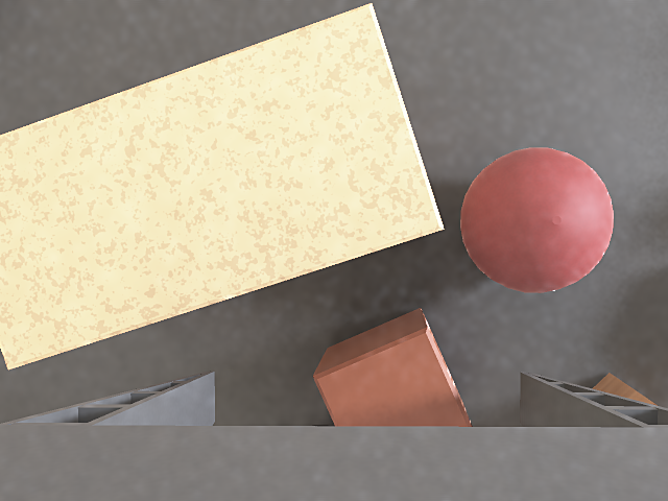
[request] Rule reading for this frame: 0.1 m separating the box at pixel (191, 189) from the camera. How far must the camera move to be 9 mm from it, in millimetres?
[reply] 91
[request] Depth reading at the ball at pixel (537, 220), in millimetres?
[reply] 114
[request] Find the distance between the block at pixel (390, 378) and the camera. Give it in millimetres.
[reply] 126
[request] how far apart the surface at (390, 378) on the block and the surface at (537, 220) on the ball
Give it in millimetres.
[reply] 51
